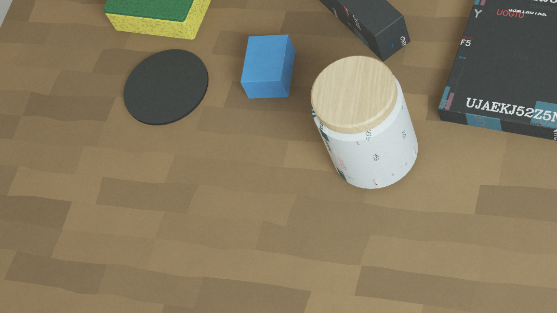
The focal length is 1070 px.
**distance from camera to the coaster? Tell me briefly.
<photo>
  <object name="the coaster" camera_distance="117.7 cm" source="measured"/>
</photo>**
The camera is 117.7 cm from the coaster.

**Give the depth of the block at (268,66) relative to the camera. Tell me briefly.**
It's 112 cm away.

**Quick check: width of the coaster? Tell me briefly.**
9.7 cm wide.

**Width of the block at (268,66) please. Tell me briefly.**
5.1 cm wide.

